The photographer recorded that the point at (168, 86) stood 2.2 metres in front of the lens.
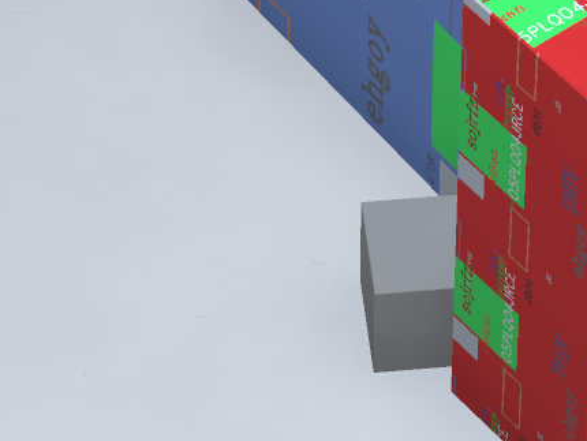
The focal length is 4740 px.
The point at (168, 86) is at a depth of 2.2 metres.
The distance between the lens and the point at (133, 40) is 2.22 metres.
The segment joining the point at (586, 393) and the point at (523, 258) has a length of 0.06 metres.
